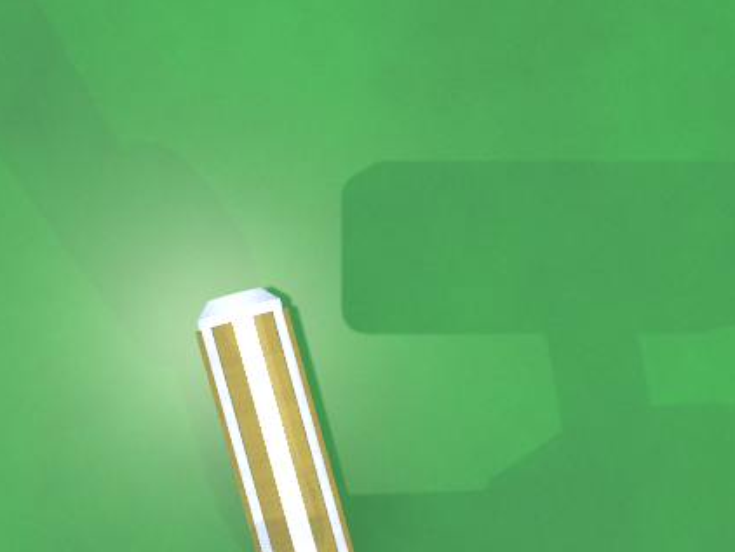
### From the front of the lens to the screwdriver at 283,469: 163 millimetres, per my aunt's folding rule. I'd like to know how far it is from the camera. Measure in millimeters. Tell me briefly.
Depth: 163 millimeters.

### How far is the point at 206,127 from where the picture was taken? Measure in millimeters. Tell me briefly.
The camera is 182 millimeters from the point at 206,127.

